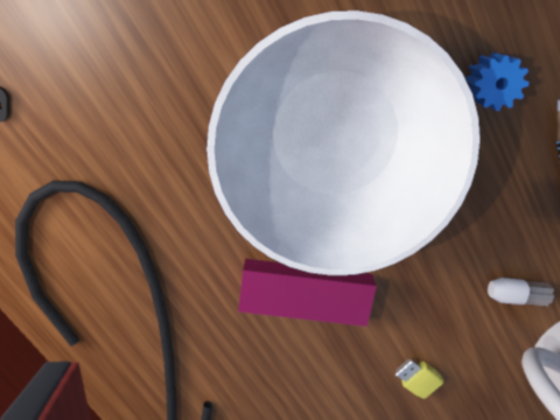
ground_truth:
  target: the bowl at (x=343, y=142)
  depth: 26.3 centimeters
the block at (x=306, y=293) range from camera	28.6 centimeters
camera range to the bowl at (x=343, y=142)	26.3 centimeters
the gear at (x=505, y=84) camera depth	24.1 centimeters
